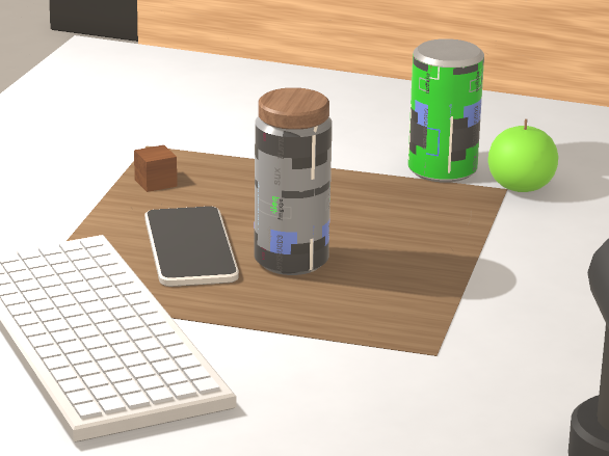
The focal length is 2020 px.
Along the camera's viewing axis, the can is 1.87 m out.
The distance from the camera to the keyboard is 1.6 m.
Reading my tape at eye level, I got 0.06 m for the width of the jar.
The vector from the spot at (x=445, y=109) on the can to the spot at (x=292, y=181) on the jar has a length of 0.23 m.
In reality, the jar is 0.06 m wide.
